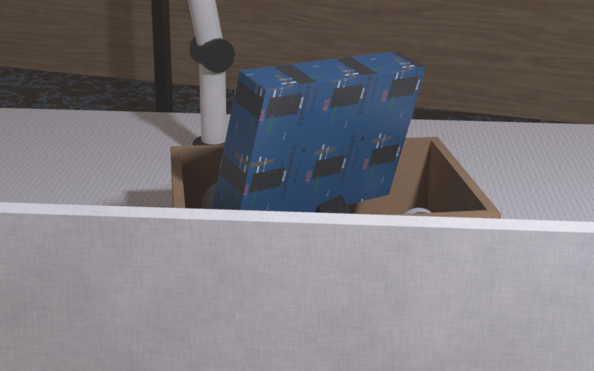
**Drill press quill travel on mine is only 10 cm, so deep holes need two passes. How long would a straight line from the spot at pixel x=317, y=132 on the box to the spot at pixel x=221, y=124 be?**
50.2 cm

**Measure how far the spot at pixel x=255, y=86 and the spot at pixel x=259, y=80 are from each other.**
1 cm

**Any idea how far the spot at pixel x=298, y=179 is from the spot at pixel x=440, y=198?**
28.2 cm

